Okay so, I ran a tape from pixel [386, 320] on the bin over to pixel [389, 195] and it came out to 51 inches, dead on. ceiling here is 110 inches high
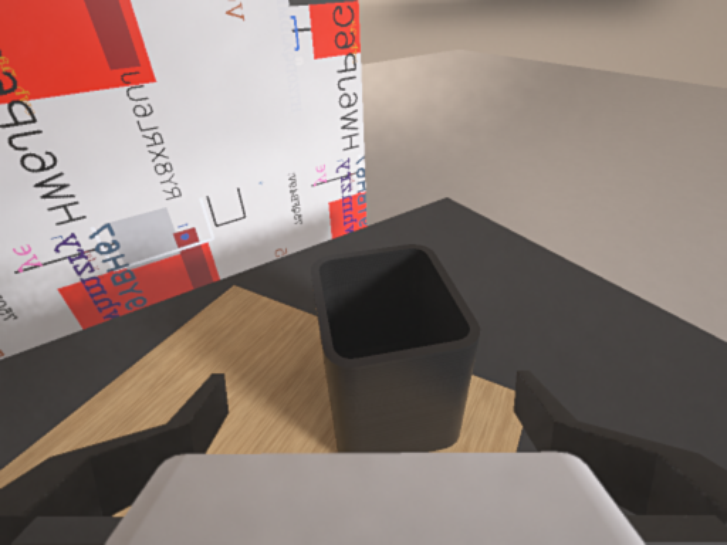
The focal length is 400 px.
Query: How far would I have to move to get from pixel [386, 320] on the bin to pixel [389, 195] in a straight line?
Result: 51 inches.
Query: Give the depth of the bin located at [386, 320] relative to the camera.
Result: Approximately 8.5 inches.
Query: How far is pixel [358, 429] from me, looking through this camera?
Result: Approximately 6.2 inches.
